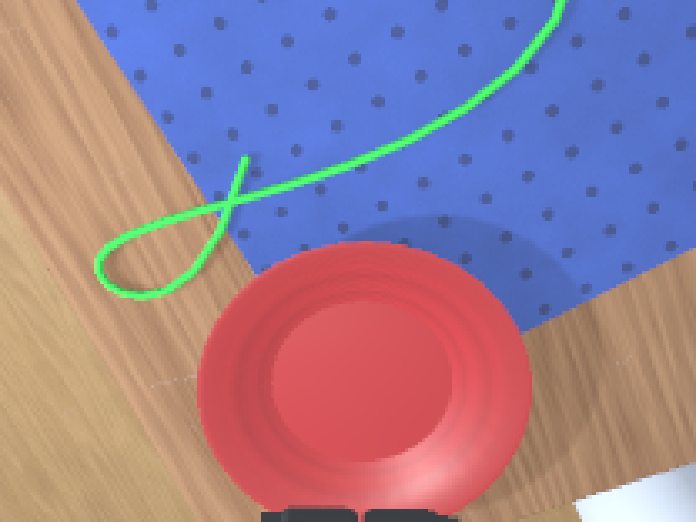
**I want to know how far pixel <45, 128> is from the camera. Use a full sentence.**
The scene depth at pixel <45, 128> is 32.6 centimetres.

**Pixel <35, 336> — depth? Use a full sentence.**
The depth of pixel <35, 336> is 106.1 centimetres.

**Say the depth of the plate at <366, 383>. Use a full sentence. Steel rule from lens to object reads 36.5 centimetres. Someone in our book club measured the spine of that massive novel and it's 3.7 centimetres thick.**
The distance from the camera to the plate at <366, 383> is 36.5 centimetres.

